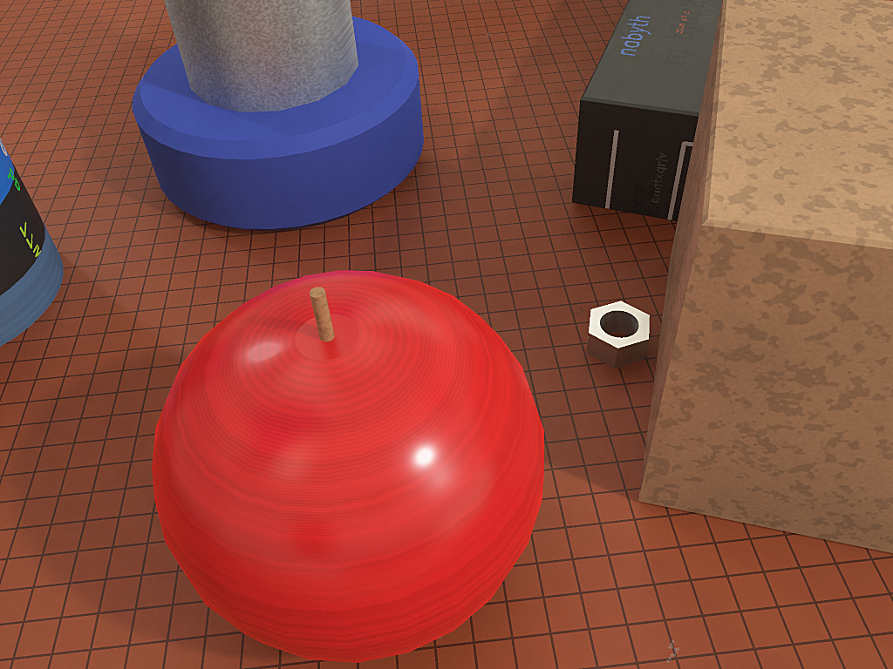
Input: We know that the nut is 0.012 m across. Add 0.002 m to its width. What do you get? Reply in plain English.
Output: That comes to 0.014 m.
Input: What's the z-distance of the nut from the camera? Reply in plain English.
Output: 0.172 m.
